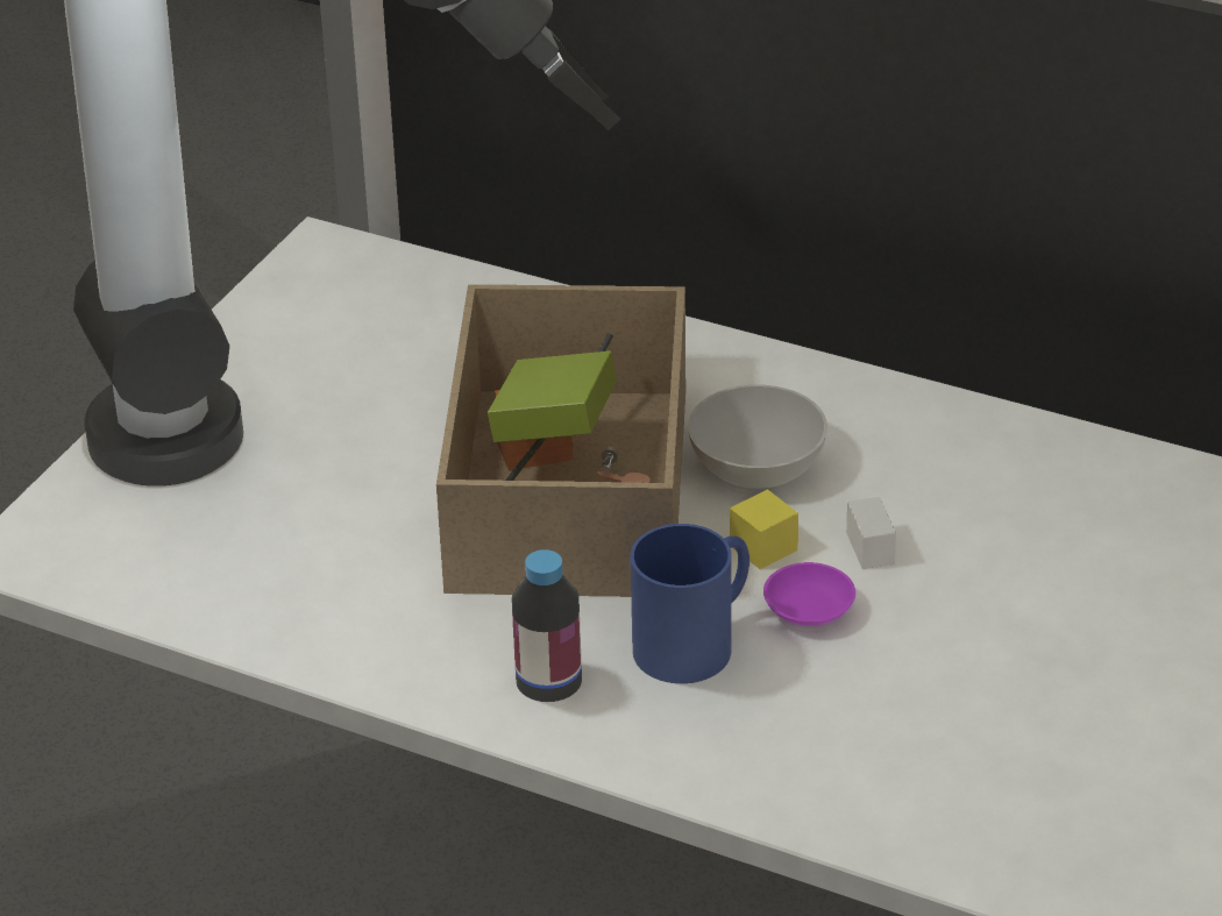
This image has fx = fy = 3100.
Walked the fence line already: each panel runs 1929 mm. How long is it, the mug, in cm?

It comes to about 13 cm.

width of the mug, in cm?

About 8 cm across.

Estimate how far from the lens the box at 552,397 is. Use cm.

I'd estimate 271 cm.

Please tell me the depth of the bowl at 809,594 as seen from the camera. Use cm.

Somewhere near 267 cm.

